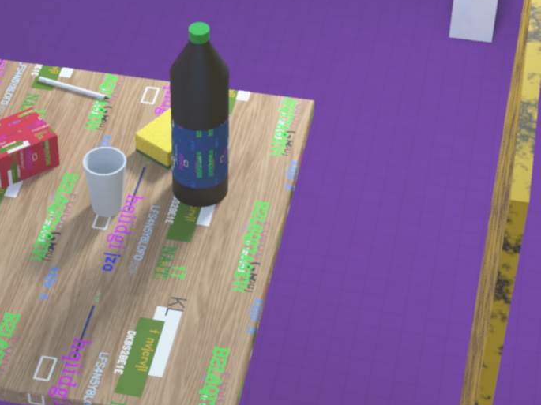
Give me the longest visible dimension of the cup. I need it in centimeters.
Roughly 11 centimetres at its longest.
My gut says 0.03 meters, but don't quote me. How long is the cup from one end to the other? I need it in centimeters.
It's 11 centimetres long.
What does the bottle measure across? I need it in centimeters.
9 centimetres or so.
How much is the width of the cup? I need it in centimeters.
I'd estimate 6 centimetres.
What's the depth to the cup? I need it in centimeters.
Maybe 235 centimetres.
